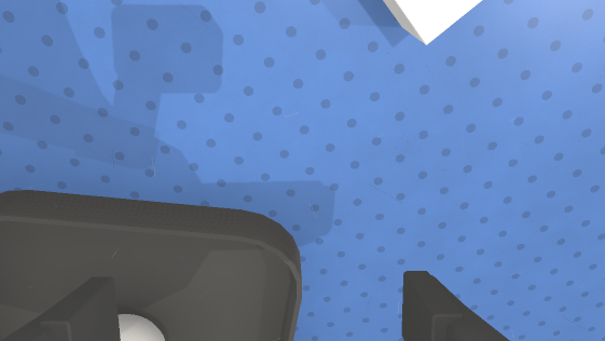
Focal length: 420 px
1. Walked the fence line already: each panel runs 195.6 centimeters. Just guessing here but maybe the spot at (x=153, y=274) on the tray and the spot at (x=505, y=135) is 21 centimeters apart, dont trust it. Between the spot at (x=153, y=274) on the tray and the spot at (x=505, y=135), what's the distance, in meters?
0.22 metres
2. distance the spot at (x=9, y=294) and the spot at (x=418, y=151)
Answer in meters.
0.267 metres
